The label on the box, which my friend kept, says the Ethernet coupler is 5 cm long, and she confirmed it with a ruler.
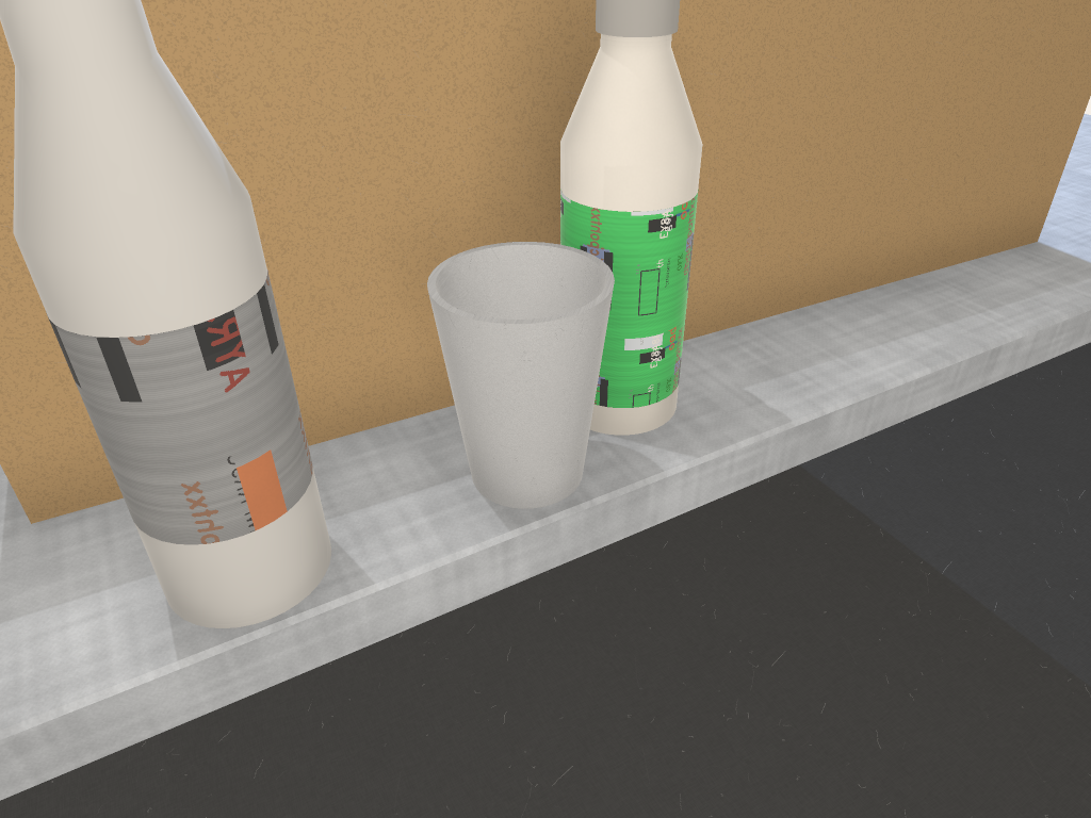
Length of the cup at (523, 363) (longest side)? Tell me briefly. I make the cup at (523, 363) about 10.4 cm.
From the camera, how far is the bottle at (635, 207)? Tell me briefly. It's about 30 cm away.
